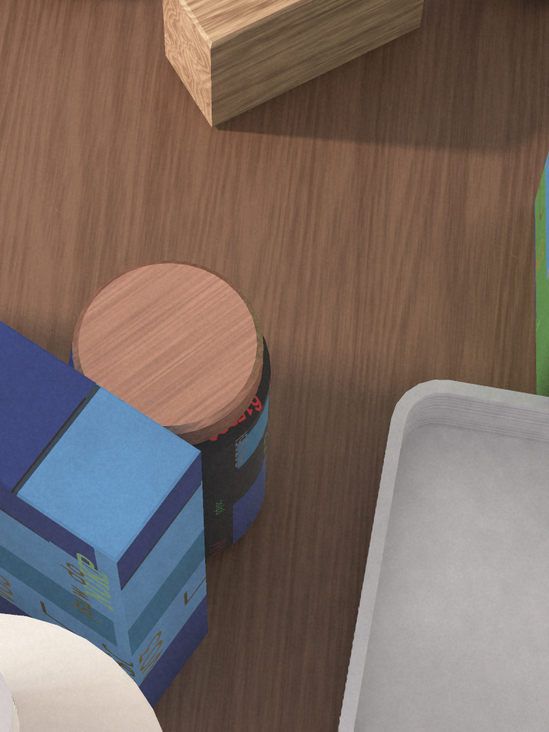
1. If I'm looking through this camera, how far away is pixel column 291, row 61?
79 cm.
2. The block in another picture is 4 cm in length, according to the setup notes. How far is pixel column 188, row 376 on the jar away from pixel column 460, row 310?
18 cm.
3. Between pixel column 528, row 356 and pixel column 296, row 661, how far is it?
14 cm.
